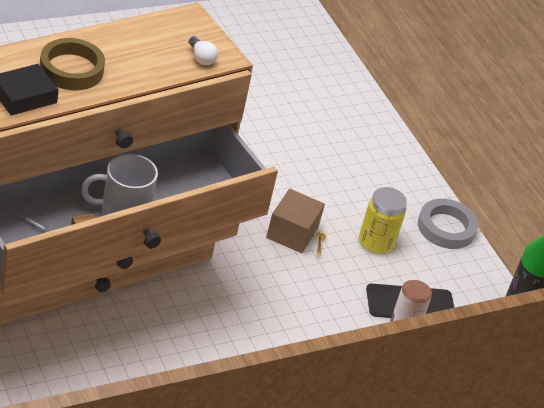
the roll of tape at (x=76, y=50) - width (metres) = 0.1
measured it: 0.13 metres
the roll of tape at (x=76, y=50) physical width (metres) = 0.13
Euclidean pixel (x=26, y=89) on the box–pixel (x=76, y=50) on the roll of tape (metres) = 0.2
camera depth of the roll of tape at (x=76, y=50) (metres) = 3.19
